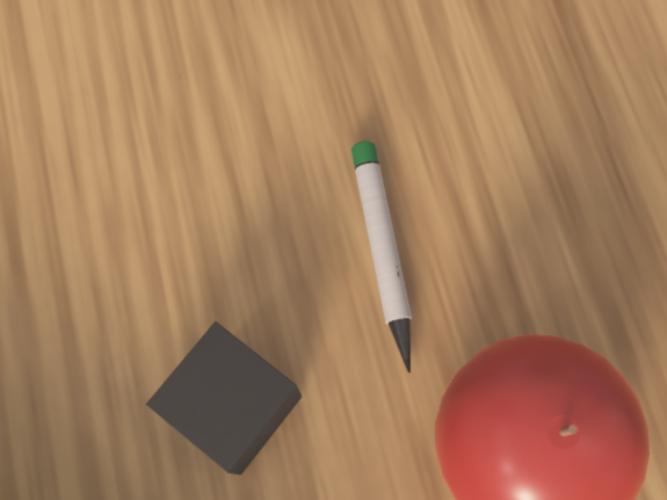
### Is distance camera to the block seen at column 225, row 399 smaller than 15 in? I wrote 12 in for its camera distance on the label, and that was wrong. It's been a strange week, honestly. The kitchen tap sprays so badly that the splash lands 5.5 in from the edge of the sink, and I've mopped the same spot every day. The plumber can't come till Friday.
yes

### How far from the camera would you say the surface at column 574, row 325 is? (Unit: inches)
12 in

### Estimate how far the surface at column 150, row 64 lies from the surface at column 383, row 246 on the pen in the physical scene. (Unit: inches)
5 in

